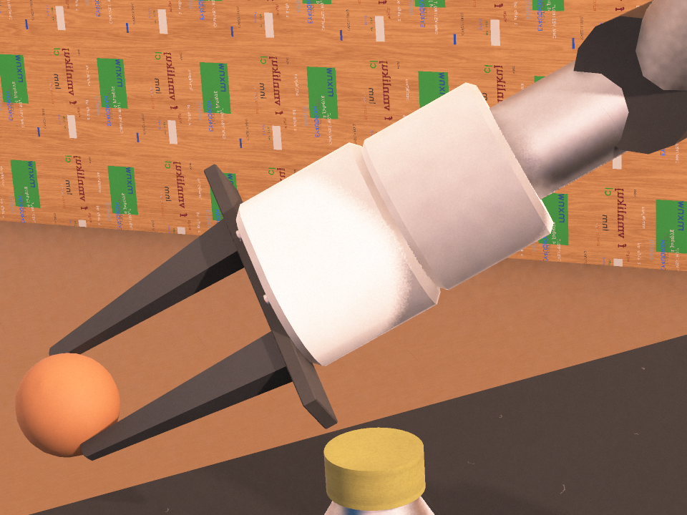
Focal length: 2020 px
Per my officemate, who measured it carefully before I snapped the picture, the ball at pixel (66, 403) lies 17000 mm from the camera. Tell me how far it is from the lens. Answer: Roughly 809 mm. The 17000 mm figure must have the wrong number or unit.
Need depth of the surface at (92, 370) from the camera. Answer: I'd estimate 820 mm.
